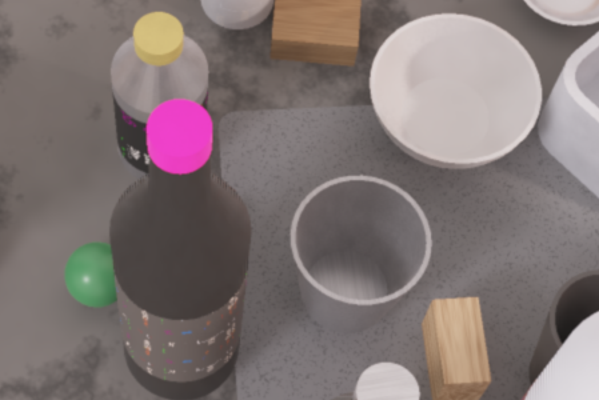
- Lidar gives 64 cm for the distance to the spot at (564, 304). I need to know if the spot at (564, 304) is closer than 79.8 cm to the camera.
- yes
